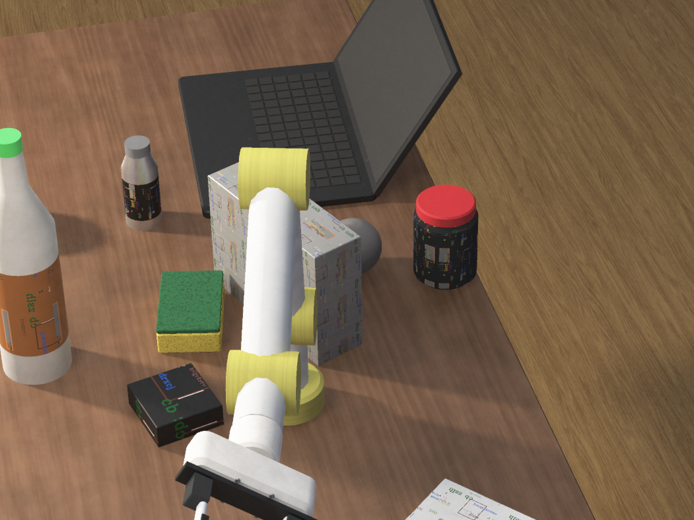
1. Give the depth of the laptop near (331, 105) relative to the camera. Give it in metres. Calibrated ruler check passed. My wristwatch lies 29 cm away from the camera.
Around 2.7 meters
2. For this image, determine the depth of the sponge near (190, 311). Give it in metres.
Around 2.32 meters
